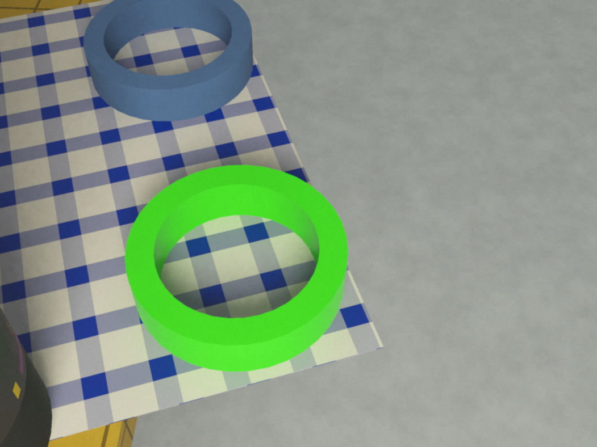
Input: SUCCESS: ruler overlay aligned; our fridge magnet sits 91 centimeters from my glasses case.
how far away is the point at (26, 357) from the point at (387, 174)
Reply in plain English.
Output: Straight-line distance, the point at (387, 174) to the point at (26, 357): 138.5 centimeters.
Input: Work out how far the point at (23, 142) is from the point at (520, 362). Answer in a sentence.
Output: From the point at (23, 142) to the point at (520, 362) it is 113.6 centimeters.
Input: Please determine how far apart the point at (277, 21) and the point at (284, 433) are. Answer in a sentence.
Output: The Euclidean distance from the point at (277, 21) to the point at (284, 433) measures 115.5 centimeters.
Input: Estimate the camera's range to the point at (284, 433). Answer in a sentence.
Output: Measured from the camera, the point at (284, 433) is 125.3 centimeters away.
